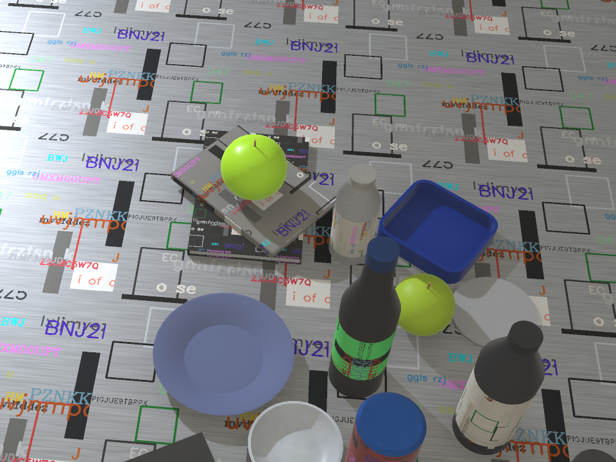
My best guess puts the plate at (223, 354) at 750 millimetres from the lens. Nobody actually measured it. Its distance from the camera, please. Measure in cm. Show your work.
True size ≈ 15.6 cm
Endpoints: (153, 354), (294, 354)
Size in the image = 294 - 153 = 141 px
Focal length ≈ 950 px
Distance = focal length × true size / size in the image = 950 × 15.6 / 141 = 105.1 cm
